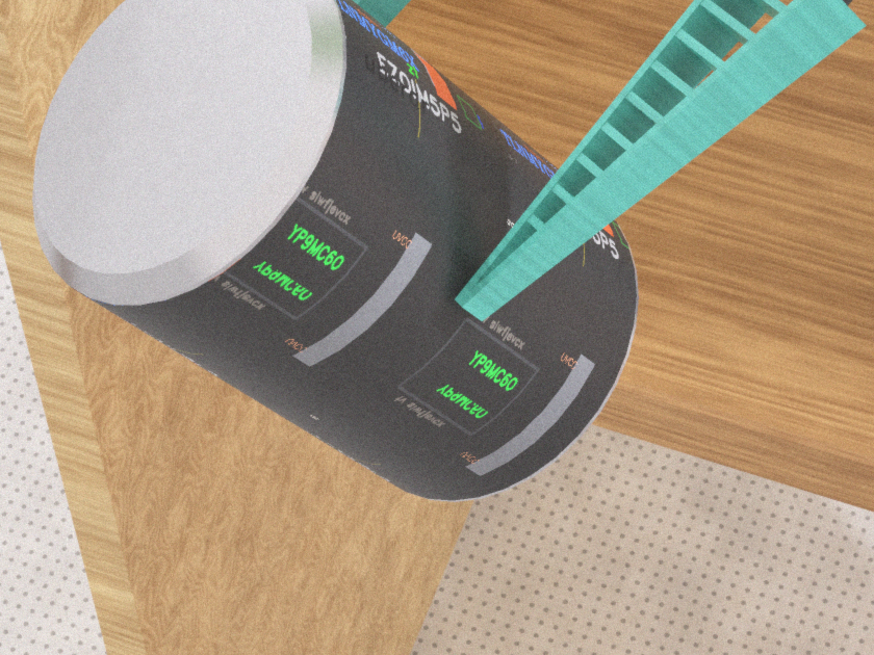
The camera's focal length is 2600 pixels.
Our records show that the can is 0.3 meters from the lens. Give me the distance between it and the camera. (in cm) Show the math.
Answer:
Depth = 30.0 cm (as stated)
So the depth is 30.0 cm.
